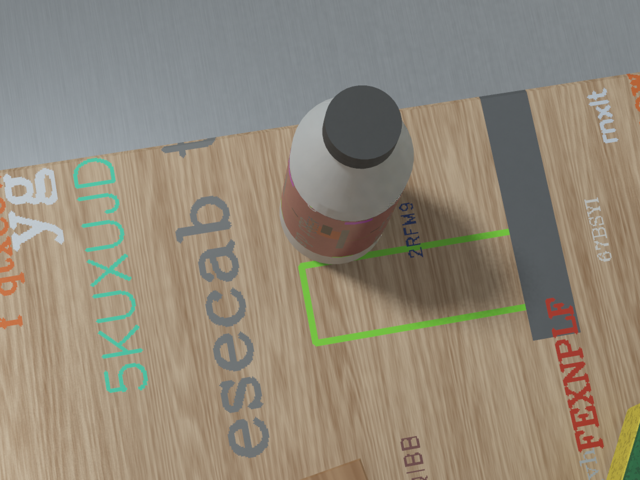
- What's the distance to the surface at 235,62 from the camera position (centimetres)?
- 167.4 cm
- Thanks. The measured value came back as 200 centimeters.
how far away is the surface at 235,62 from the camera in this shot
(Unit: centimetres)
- 200 cm
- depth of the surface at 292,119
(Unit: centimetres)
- 198.8 cm
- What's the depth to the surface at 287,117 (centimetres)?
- 198.8 cm
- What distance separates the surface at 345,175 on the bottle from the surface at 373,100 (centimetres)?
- 4 cm
